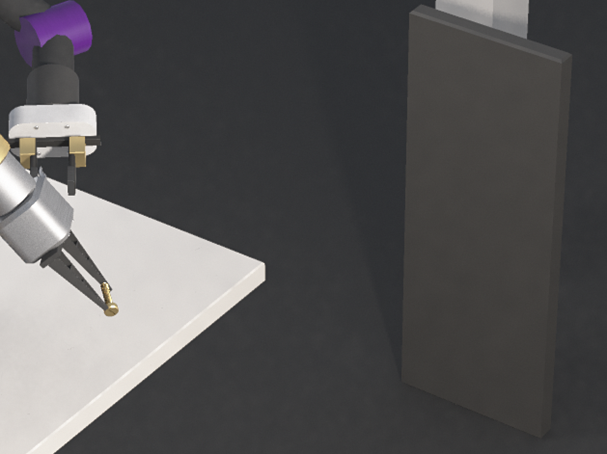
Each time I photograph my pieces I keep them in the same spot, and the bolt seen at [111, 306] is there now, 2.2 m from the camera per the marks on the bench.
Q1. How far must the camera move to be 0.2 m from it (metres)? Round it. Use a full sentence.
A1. That would be 2 m.

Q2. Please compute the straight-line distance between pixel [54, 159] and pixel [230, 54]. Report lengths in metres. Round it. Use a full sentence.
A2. The direct distance between pixel [54, 159] and pixel [230, 54] works out to 0.4 m.

